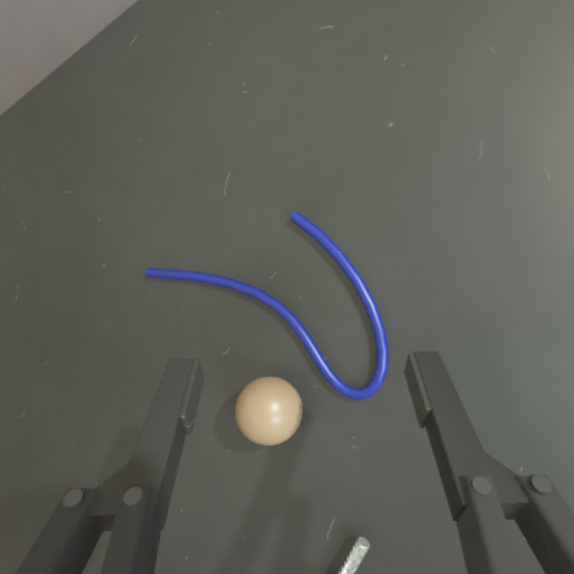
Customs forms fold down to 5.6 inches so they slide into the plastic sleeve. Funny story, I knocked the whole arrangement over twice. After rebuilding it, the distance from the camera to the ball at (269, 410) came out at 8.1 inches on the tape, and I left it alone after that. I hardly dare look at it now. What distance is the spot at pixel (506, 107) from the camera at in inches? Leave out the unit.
7.5
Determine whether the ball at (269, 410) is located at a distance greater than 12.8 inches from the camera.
No.
